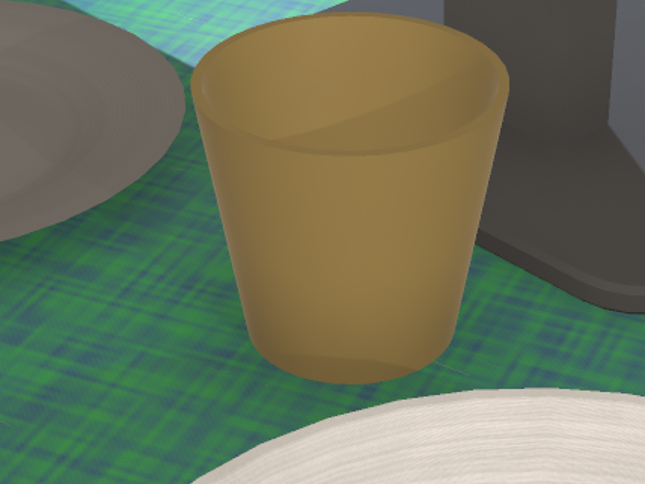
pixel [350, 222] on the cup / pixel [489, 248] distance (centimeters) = 10.5
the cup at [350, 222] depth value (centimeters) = 49.8
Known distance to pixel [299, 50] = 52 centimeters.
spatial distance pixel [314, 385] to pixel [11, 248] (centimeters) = 11.4
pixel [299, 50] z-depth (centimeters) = 52
